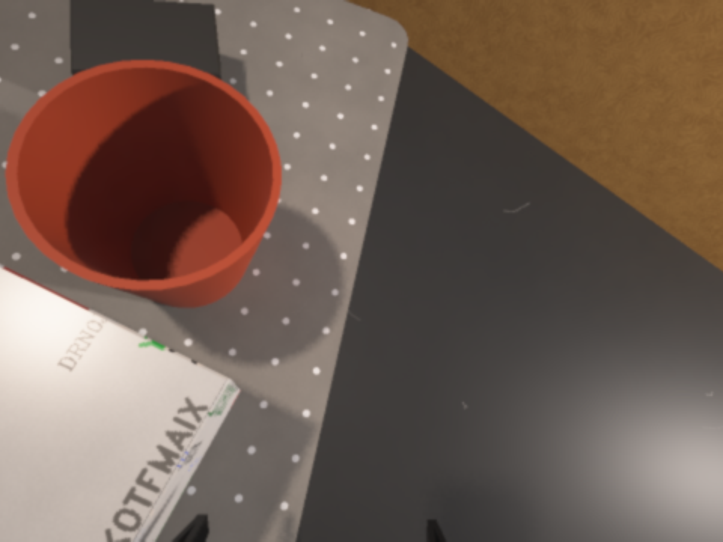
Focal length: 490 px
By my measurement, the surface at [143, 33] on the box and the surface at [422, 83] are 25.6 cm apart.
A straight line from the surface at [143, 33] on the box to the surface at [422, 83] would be 25.6 cm long.
